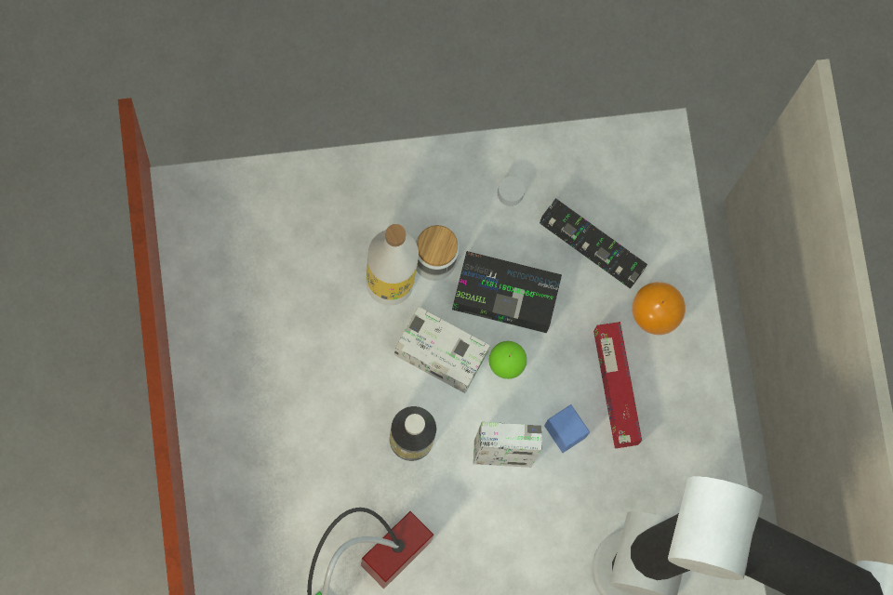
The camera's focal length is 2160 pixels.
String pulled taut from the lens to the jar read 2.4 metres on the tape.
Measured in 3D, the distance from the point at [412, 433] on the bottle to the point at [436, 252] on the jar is 0.21 metres.
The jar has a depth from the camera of 2.4 metres.
